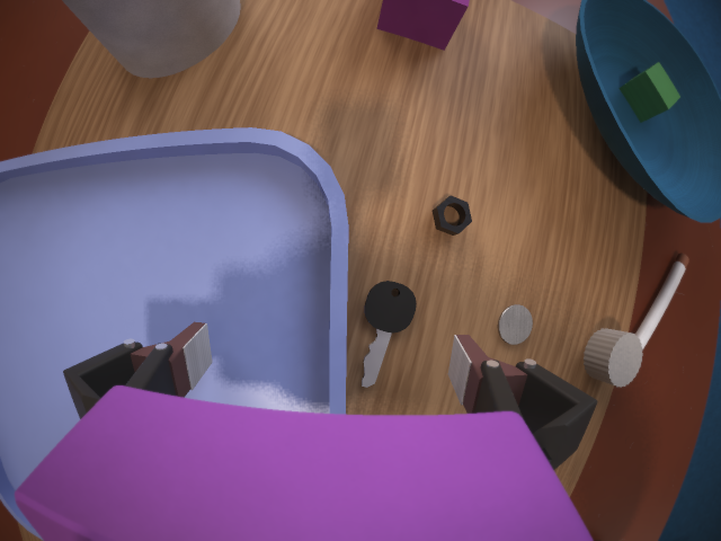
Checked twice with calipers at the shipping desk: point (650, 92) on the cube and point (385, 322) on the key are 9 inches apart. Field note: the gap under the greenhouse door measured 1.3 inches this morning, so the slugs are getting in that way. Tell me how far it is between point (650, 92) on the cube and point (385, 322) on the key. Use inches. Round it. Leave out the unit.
9
